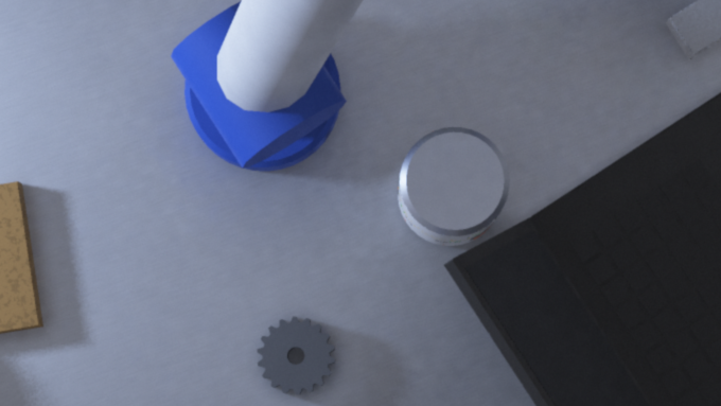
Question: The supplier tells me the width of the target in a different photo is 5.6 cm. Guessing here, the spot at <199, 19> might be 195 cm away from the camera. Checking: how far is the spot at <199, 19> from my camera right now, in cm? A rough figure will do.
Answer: 171 cm

